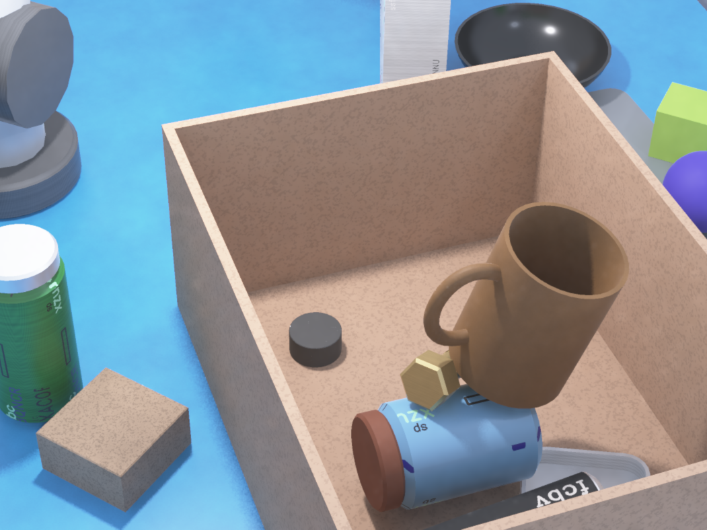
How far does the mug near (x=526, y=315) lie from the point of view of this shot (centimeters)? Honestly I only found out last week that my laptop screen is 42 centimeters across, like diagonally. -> 87.8 cm
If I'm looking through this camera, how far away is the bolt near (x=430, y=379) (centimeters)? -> 92.3 cm
